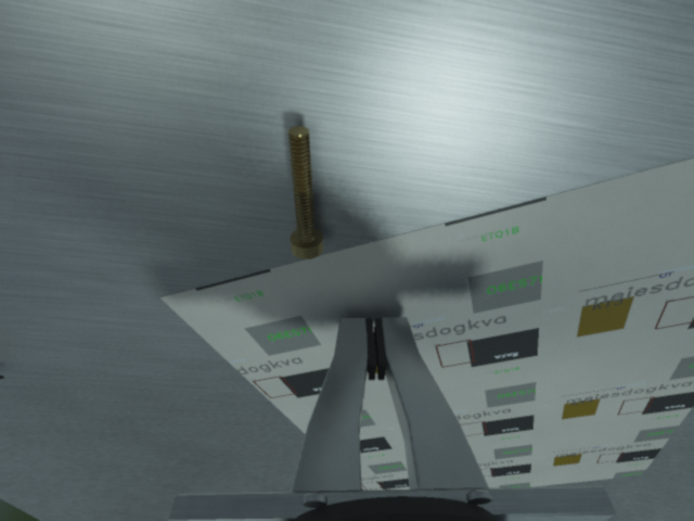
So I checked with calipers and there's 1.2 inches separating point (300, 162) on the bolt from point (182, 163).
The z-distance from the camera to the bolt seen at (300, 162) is 3.2 inches.
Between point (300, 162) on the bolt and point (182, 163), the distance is 1.2 inches.
